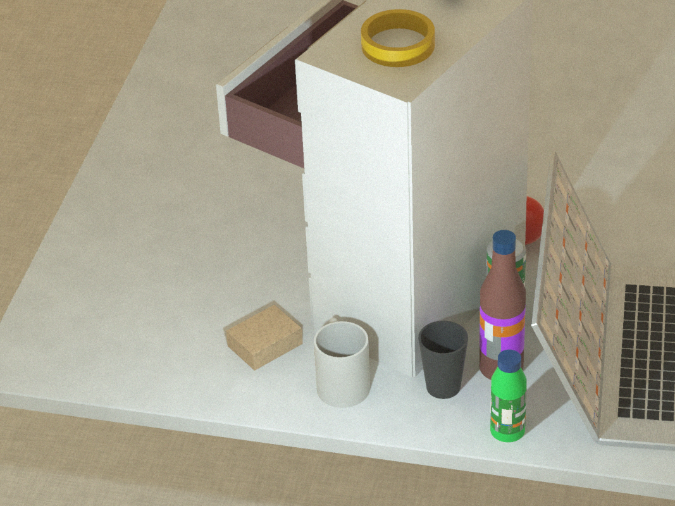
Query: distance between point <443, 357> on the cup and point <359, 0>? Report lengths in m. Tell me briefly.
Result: It's about 0.98 m.
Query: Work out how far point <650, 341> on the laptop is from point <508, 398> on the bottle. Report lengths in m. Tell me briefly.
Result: My estimate is 0.28 m.
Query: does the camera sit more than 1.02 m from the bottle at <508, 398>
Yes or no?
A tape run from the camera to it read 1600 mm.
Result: yes
